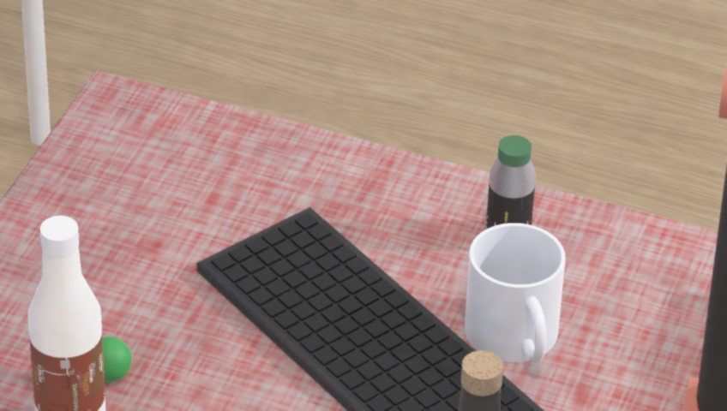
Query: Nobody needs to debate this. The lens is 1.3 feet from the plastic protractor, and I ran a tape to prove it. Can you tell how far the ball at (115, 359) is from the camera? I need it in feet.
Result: approximately 8 feet
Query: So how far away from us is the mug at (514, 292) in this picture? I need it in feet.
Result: approximately 8 feet
